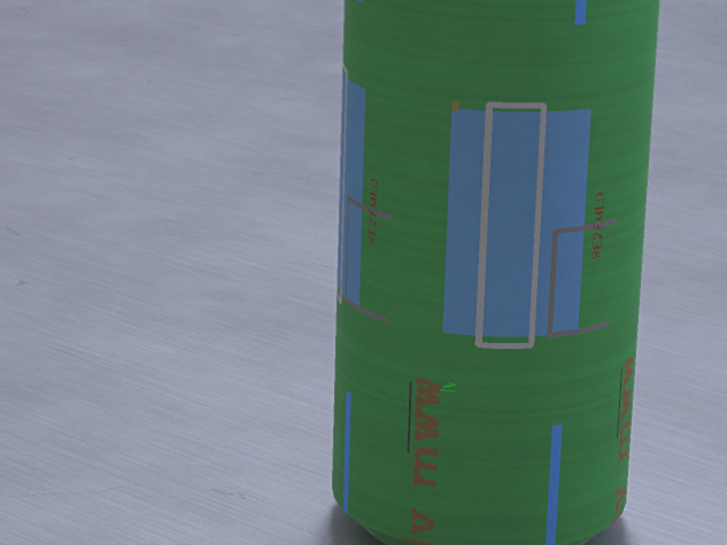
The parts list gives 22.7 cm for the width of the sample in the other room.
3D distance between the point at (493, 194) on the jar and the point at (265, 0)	59.5 cm
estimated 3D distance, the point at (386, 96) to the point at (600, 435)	8.4 cm
